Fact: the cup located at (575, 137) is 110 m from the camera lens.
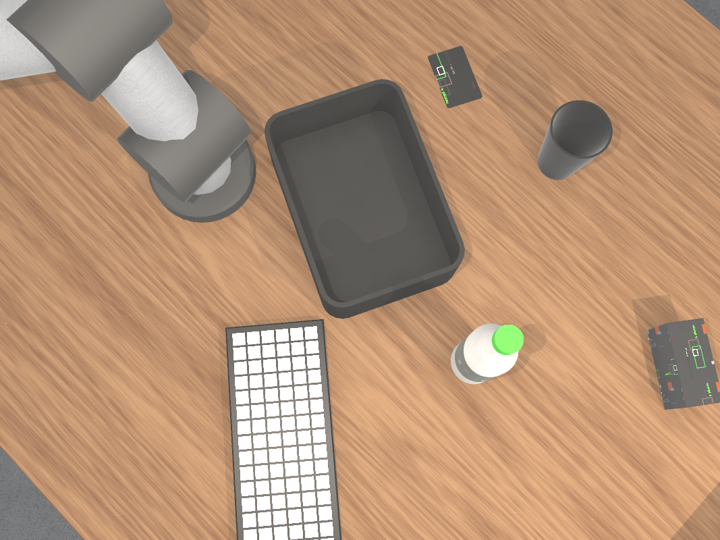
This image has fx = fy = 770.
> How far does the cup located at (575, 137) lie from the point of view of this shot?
That 110 m doesn't fit this picture. I'd estimate 1.057 m.
